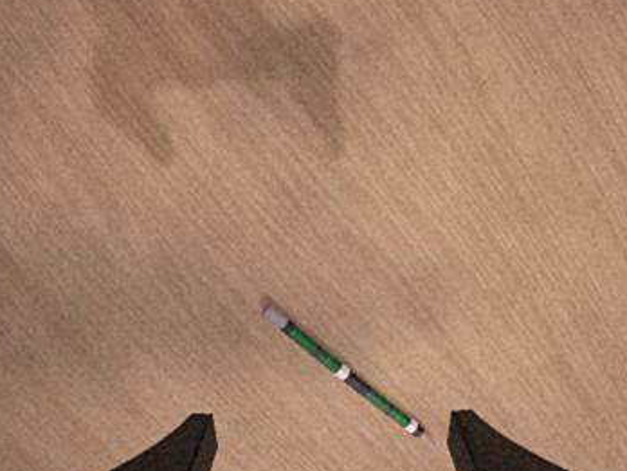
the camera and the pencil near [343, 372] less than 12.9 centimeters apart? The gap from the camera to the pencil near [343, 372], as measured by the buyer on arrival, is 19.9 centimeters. No
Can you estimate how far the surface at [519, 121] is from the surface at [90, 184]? 18.5 centimeters
